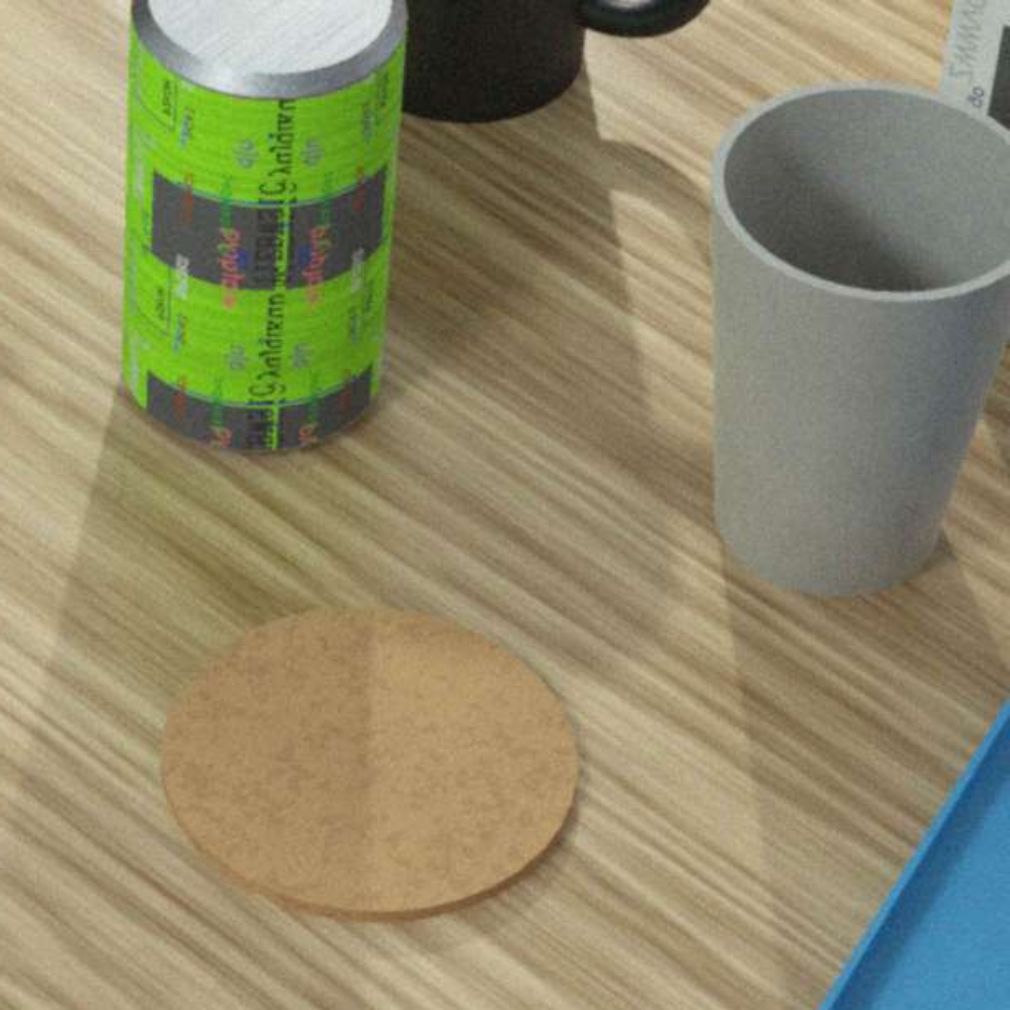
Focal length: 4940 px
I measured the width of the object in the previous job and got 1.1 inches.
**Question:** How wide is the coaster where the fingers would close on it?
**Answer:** 3.8 inches

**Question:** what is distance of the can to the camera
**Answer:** Close to 46.4 inches.

